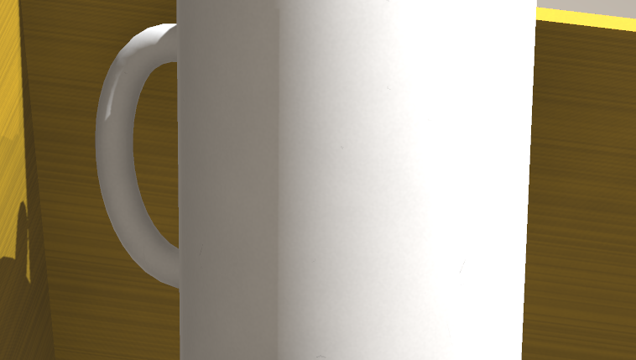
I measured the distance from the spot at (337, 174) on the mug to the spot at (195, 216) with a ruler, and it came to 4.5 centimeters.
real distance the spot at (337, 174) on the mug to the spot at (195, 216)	4.5 centimeters.
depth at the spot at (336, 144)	32.1 centimeters.
